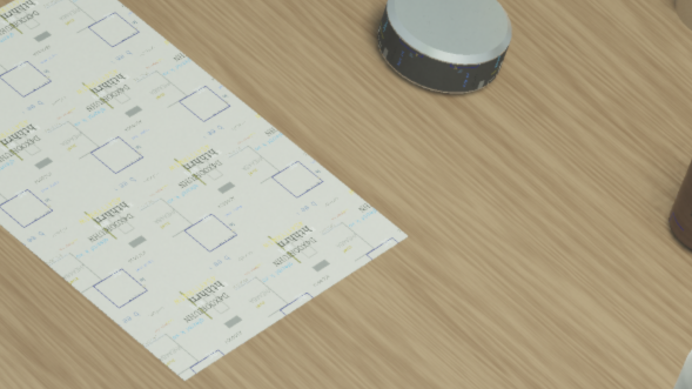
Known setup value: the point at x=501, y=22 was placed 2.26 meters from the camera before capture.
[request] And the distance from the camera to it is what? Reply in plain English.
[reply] It's 2.26 meters away.
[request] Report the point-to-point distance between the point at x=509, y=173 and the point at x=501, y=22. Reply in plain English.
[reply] I get 0.09 meters.
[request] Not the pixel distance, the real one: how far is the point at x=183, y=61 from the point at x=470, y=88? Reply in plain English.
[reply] 0.15 meters
